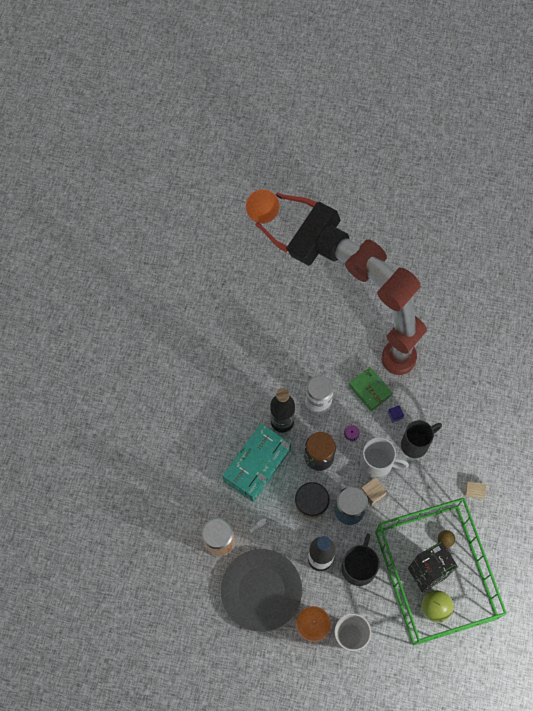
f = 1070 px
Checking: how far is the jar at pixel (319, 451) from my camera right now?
2.59 m
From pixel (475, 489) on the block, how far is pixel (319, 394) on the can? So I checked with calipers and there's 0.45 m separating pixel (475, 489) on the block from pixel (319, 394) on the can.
0.45 m
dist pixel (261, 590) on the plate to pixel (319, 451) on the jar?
0.36 m
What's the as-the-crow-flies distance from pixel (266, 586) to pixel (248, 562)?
0.07 m
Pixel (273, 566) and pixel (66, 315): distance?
0.85 m
